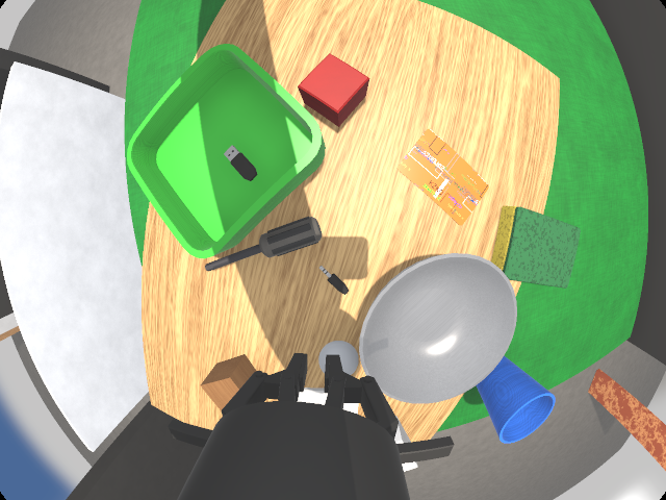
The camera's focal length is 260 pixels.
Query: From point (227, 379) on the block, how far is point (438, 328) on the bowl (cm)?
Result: 22.5cm.
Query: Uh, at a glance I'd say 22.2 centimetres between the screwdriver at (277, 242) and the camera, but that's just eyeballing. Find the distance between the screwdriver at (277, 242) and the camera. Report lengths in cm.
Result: 21.6cm.
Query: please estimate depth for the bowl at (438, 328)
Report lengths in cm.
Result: 24.6cm.
